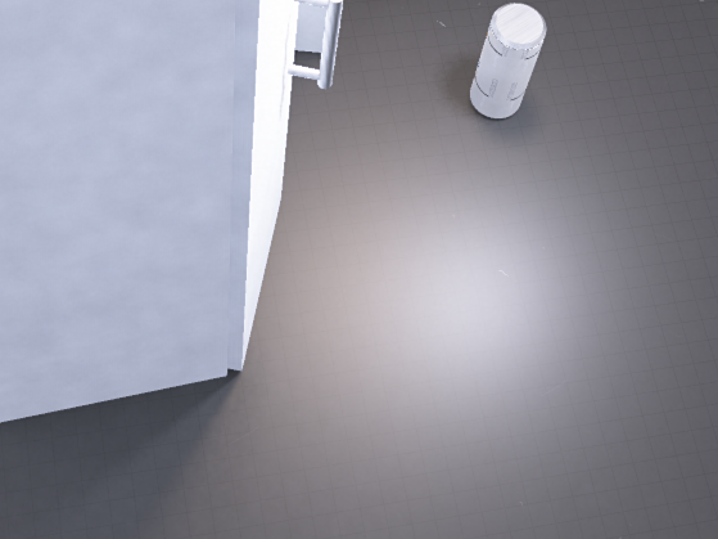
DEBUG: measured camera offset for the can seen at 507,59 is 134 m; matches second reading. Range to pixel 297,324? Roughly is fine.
That's 132 cm.
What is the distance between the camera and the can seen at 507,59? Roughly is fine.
I think there's been a mix-up: it looks like 134 cm, not 134 m.
